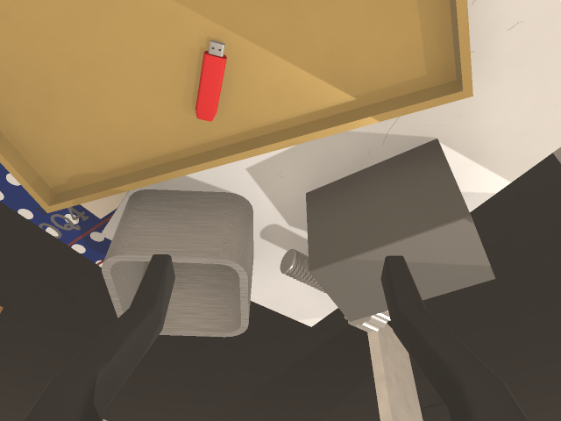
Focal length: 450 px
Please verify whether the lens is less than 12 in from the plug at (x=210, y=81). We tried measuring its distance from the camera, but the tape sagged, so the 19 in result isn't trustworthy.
yes

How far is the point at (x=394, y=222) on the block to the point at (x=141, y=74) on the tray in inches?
about 7 in

